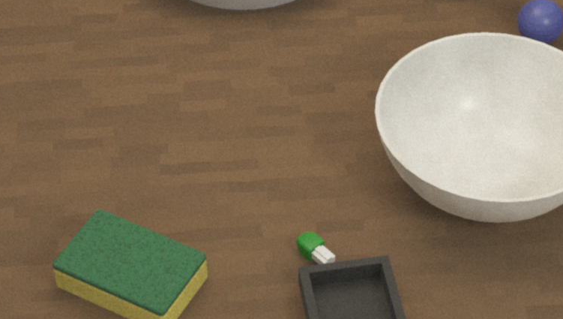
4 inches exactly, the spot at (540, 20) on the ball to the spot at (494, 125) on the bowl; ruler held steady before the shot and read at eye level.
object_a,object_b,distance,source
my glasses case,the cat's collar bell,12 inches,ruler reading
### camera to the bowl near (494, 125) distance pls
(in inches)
40.8 inches

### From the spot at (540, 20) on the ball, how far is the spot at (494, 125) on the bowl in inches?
4 inches

